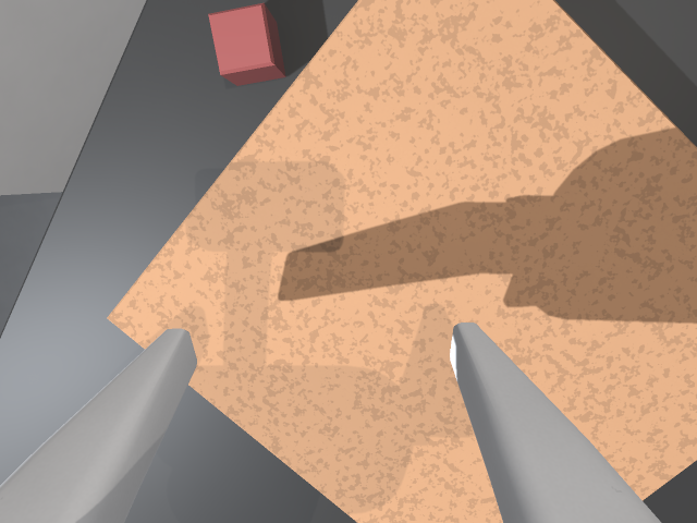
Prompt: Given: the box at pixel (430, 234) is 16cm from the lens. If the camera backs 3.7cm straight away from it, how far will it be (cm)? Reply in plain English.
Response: It works out to 19.7cm.

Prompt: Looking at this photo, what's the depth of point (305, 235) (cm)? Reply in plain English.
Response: Along the camera's viewing axis, point (305, 235) is 16.3cm out.

